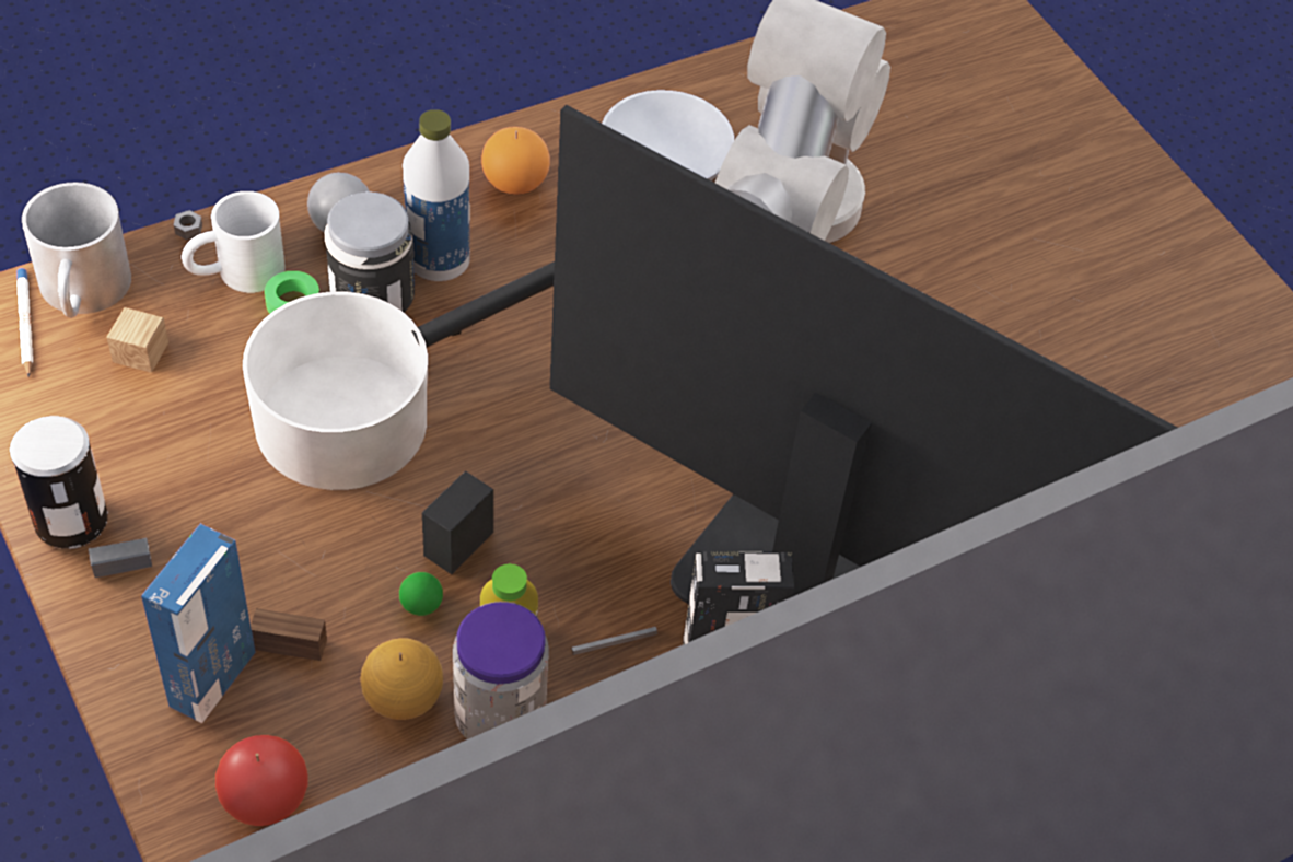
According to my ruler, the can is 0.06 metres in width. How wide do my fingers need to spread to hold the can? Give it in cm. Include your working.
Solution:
Physical size = 6.0 cm, as given
Answer: 6.0 cm
